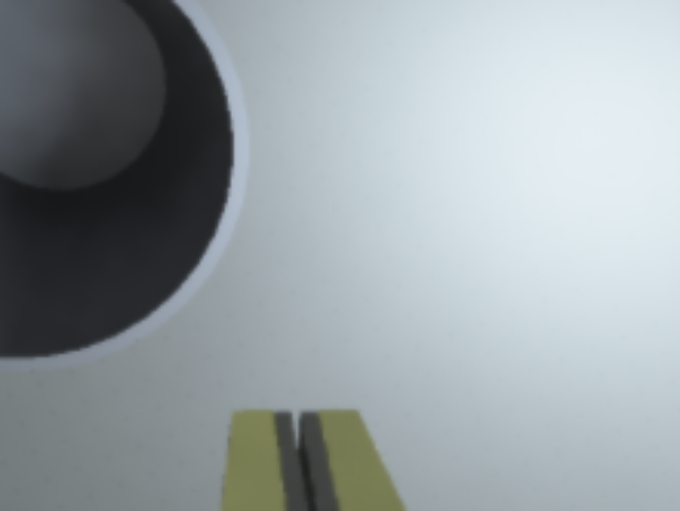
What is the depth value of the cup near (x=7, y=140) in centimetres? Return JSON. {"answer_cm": 25.8}
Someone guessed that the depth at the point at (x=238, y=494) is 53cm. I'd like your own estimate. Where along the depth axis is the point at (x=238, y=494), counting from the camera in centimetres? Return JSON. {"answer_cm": 10.4}
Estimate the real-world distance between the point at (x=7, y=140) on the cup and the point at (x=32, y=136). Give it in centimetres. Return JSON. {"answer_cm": 0.7}
